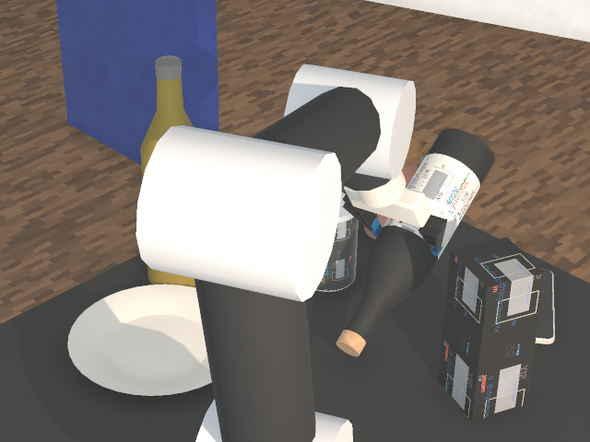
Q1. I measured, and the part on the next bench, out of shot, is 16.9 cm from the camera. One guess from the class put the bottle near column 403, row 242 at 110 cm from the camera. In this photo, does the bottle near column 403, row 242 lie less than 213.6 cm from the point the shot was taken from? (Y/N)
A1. Y

